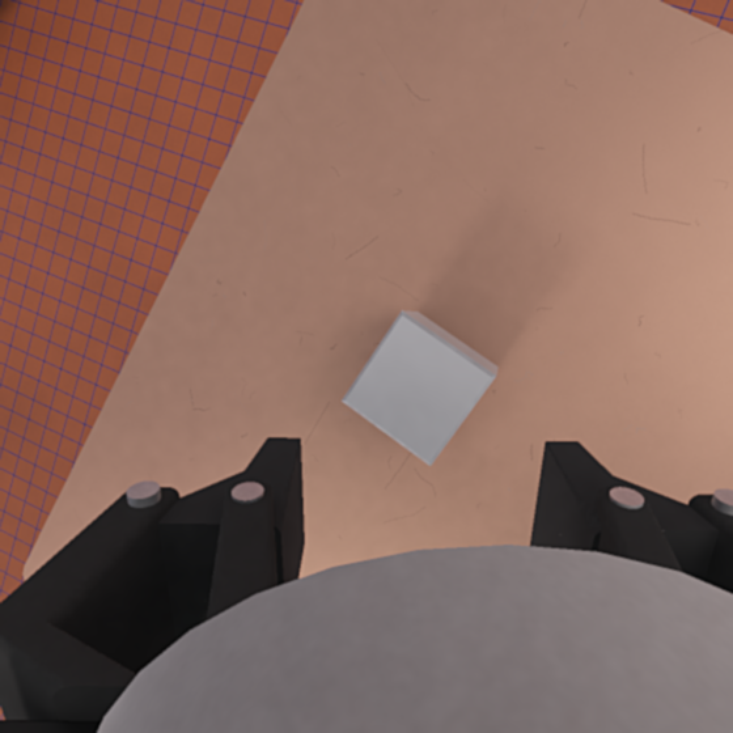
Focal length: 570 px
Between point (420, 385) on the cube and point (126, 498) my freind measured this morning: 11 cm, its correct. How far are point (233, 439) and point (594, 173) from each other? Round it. ~17 cm
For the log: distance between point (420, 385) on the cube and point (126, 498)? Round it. 11 cm
